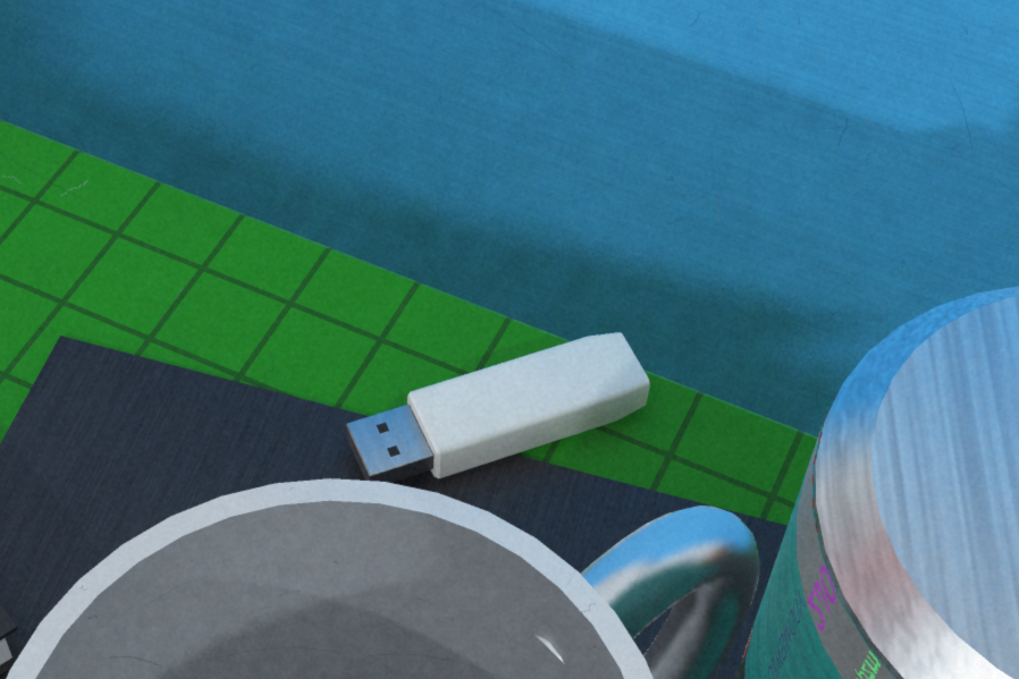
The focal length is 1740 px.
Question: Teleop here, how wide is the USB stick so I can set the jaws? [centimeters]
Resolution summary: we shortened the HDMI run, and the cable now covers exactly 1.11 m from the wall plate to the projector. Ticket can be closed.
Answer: 1.6cm

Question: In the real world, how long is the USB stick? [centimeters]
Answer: 5.4cm

